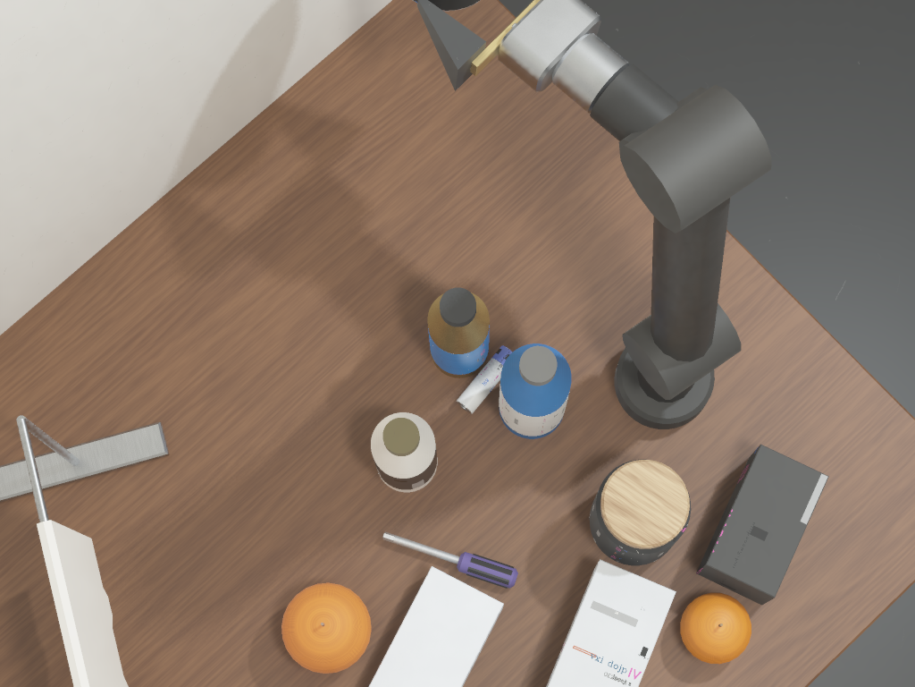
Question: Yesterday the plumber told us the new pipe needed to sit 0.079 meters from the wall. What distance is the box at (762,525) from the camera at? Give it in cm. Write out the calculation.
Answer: Actual size: about 12.3 cm
Edges: (732, 590), (793, 459)
Size in the image = sqrt((793 - 732)^2 + (590 - 459)^2) = 145 px
Focal length: about 1830 px
Distance from the camera = focal length * actual size / size in the image = 1830 * 12.3 / 145 = 155.2 cm
